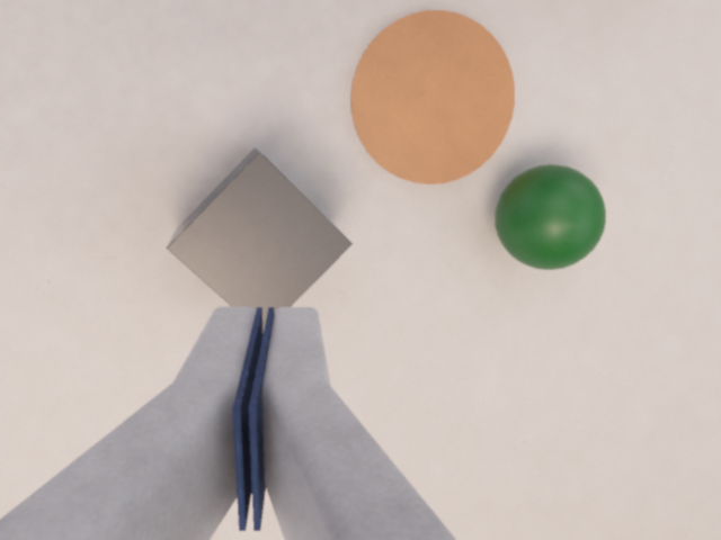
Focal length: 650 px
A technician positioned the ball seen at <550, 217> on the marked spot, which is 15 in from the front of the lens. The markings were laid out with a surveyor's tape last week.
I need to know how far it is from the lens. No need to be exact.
15 in
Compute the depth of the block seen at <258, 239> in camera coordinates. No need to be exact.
13 in
